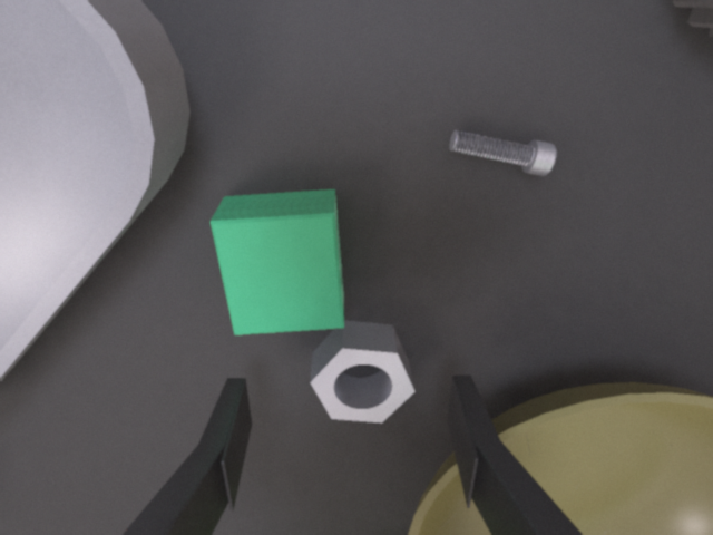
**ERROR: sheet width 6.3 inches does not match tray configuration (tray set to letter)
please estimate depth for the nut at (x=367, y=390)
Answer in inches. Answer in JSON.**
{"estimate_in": 5.9}

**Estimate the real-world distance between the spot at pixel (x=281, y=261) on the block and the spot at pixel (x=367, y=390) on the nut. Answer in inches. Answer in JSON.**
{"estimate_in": 2.2}

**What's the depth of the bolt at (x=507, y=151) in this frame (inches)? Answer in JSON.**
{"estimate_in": 4.6}

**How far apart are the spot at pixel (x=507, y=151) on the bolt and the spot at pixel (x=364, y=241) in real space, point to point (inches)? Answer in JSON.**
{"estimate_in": 1.7}

